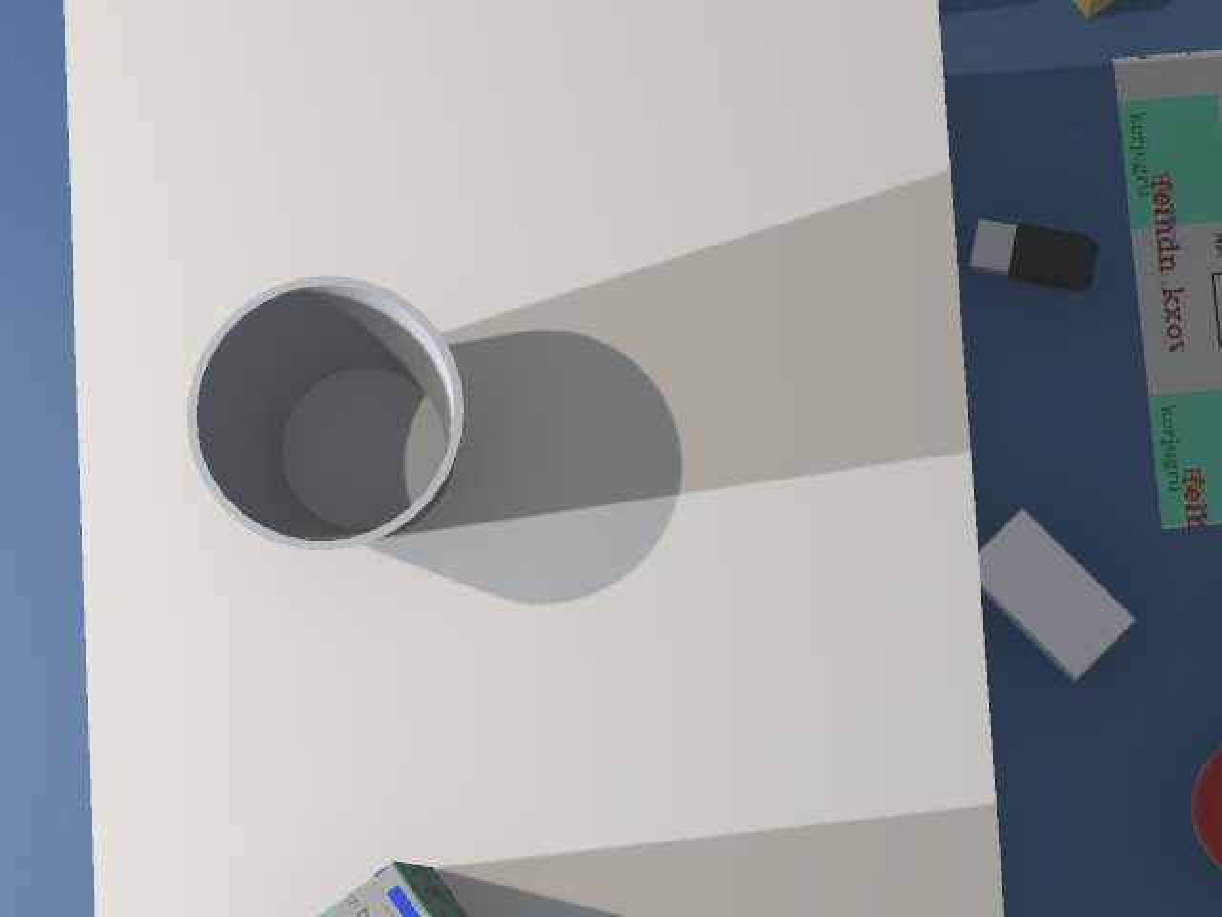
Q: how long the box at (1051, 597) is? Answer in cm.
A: 6.7 cm
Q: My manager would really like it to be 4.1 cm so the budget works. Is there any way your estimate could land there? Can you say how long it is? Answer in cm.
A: 6.7 cm
